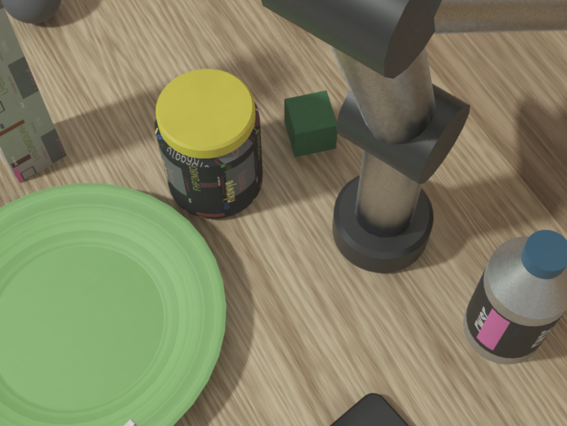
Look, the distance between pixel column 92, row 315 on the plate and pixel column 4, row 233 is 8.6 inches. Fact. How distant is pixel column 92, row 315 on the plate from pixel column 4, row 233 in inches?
8.6 inches

